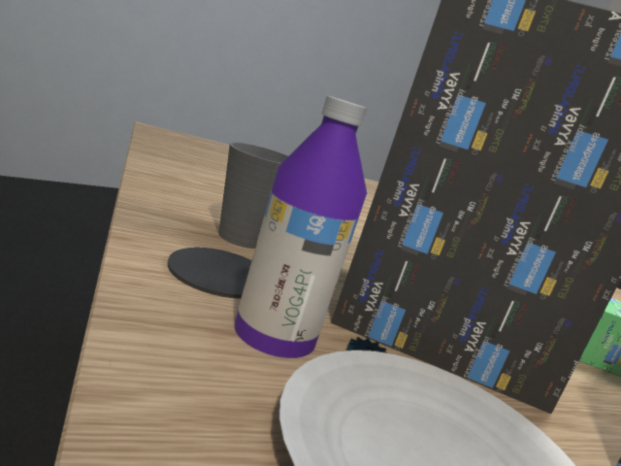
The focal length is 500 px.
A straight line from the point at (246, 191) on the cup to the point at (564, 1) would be 33.6 centimeters long.
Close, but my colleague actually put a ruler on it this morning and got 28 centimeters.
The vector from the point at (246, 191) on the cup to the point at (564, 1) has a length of 28 centimeters.
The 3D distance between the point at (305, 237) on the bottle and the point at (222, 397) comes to 9.7 centimeters.
